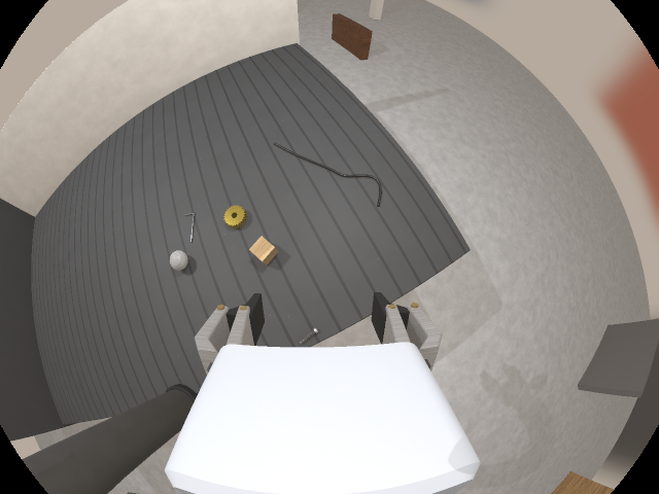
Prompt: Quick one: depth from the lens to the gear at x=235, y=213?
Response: 440 mm

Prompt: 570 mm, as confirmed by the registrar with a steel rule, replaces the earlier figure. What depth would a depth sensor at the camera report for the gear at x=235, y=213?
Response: 570 mm

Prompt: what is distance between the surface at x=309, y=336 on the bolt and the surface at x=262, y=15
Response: 1242 mm

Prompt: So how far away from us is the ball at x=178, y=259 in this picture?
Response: 500 mm

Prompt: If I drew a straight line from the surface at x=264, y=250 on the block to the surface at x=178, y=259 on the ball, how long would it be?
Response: 232 mm

